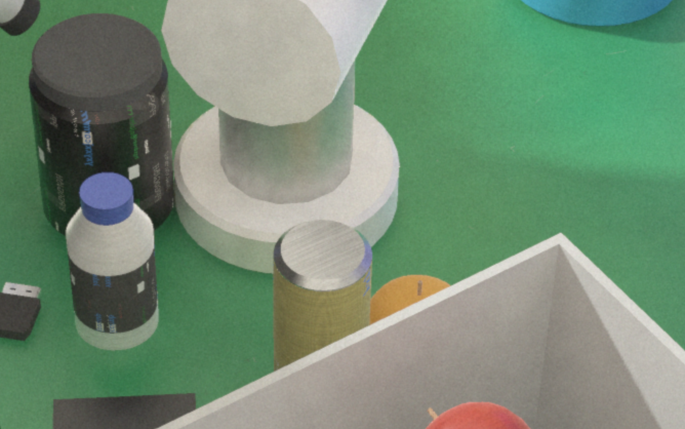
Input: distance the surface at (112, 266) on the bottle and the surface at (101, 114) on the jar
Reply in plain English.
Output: Roughly 9.5 centimeters in a straight line.
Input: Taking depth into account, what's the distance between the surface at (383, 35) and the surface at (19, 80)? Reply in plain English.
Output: That's roughly 25.2 centimeters.
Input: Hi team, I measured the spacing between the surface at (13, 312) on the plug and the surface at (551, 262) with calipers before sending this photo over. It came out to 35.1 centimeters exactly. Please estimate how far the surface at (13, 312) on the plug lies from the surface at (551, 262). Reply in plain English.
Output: From what you told me, 35.1 centimeters.
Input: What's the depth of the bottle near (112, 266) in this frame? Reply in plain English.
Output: Depth: 120 centimeters.
